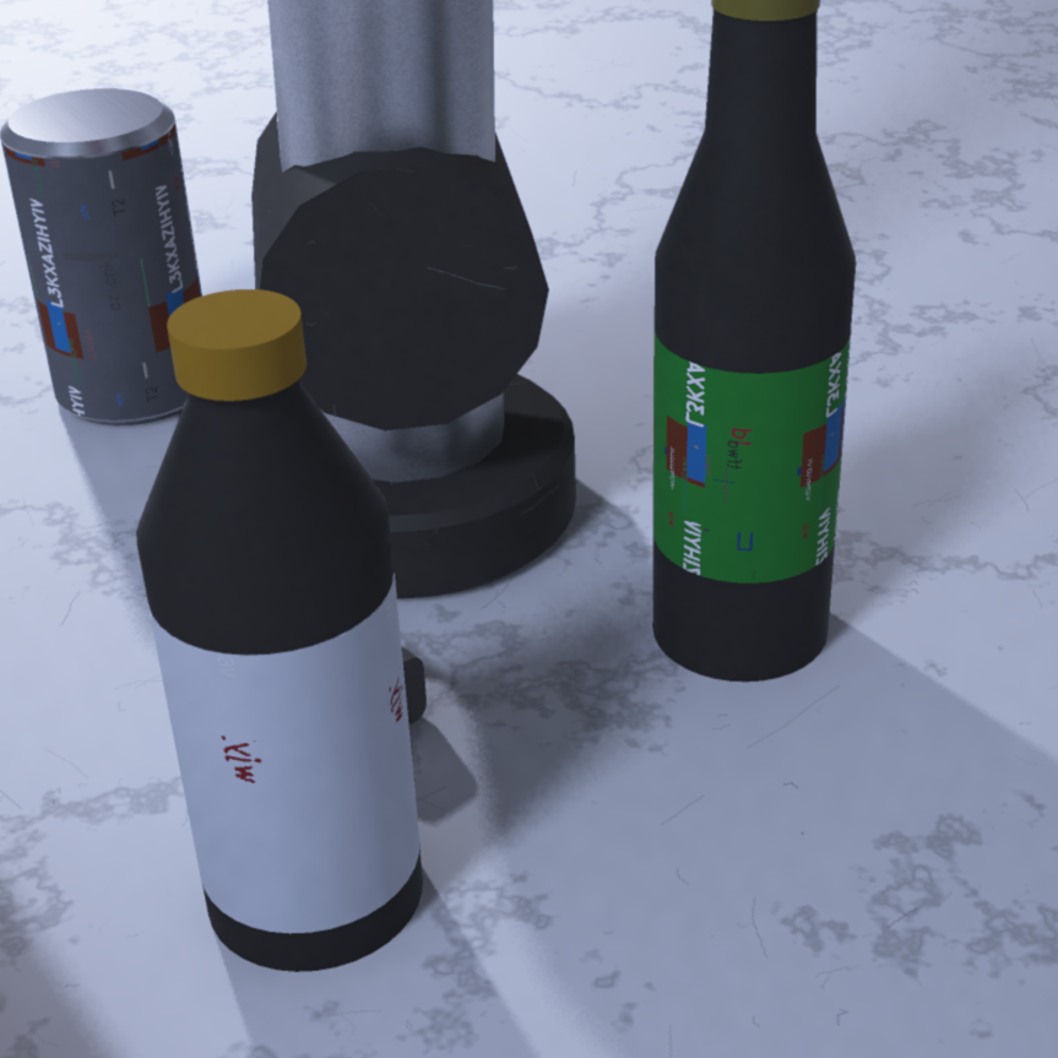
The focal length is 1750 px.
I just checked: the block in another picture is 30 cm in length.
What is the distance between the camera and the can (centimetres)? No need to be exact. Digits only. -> 67
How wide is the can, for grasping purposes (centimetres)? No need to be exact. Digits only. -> 6
